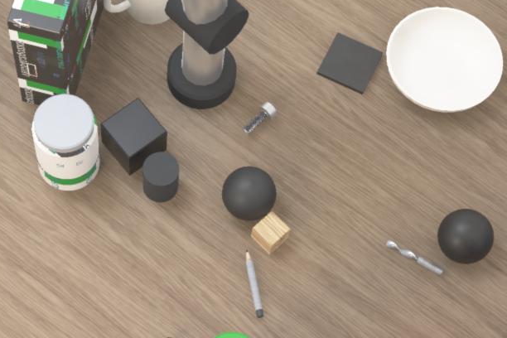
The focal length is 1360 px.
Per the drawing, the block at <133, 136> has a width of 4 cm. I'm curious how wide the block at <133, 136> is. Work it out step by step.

True span ≈ 4.0 cm (as stated)
No estimate is needed, so the answer is 4.0 cm.
